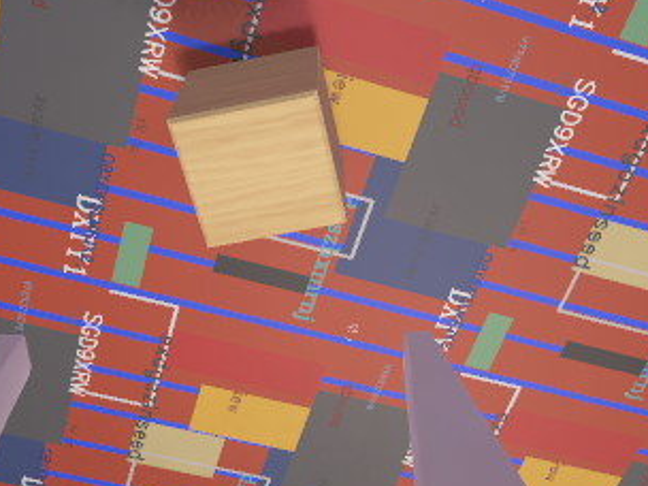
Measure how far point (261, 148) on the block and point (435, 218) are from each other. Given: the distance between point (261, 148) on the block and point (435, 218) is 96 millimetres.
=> 96 millimetres.
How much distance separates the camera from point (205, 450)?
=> Approximately 383 millimetres.
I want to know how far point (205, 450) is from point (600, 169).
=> Approximately 217 millimetres.
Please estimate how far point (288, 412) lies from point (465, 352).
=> Approximately 84 millimetres.
